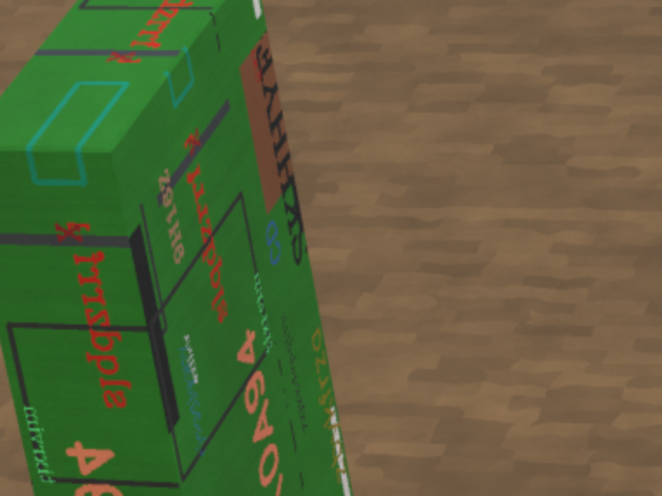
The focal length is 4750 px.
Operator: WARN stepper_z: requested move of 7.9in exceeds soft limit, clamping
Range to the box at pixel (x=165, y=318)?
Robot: 40in
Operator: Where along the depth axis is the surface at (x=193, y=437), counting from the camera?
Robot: 40.6in
